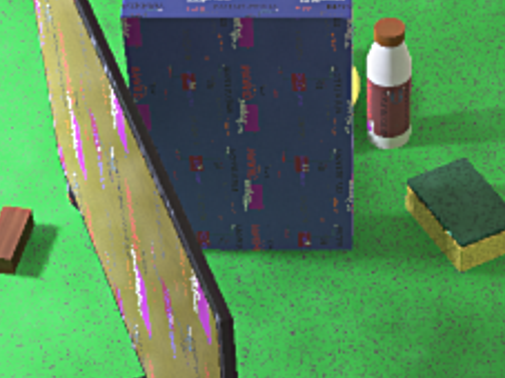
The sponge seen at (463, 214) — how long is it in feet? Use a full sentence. The longest visible dimension of the sponge seen at (463, 214) is 0.4 feet.
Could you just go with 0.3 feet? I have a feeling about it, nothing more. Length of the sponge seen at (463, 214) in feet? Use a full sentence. The span of the sponge seen at (463, 214) along its longest direction is 0.4 feet.
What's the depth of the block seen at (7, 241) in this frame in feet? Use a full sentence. The scene depth at the block seen at (7, 241) is 5.8 feet.
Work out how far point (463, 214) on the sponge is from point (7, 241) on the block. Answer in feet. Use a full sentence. From point (463, 214) on the sponge to point (7, 241) on the block it is 1.4 feet.
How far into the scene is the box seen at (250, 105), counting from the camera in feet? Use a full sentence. The camera is separated from the box seen at (250, 105) by 5.4 feet.
